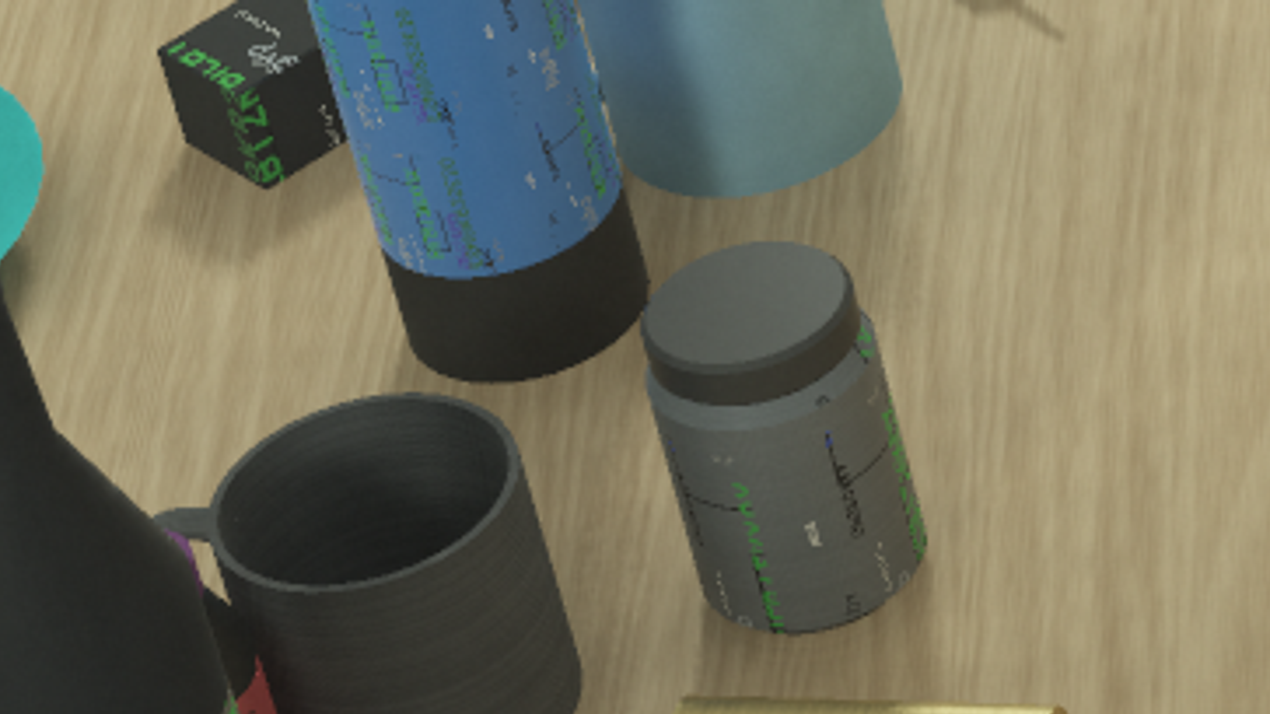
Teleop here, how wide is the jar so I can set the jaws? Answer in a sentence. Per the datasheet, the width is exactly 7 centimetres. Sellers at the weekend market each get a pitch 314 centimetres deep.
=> It's 7 centimetres, as stated.
